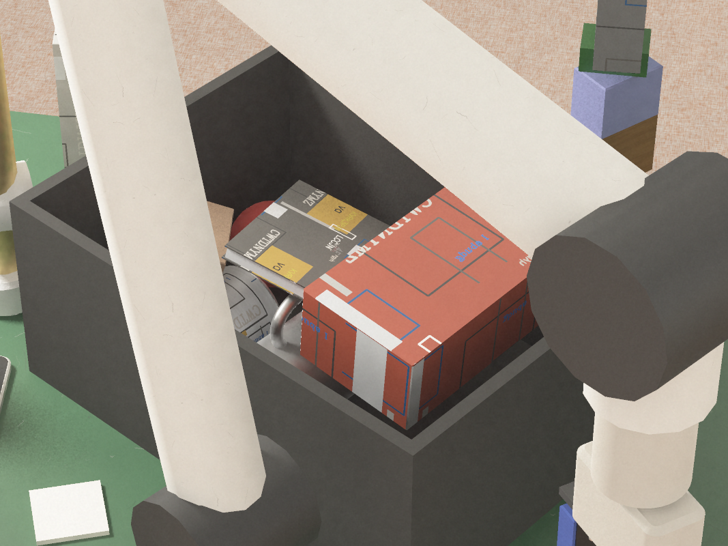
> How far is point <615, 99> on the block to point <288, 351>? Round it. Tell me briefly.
roughly 0.3 metres
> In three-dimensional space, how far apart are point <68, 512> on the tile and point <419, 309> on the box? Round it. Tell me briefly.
They're about 0.3 metres apart.
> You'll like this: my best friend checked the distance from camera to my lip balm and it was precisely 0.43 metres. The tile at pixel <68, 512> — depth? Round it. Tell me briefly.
The tile at pixel <68, 512> sits about 1.7 metres away.
